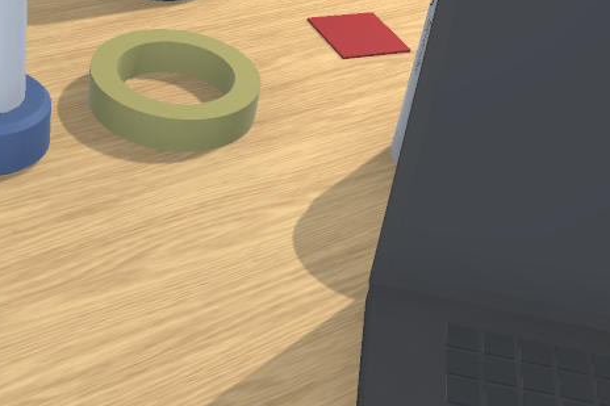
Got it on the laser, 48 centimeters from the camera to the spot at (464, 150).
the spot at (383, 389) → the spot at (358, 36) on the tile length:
33 centimeters
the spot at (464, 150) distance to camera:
48 centimeters
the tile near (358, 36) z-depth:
72 centimeters
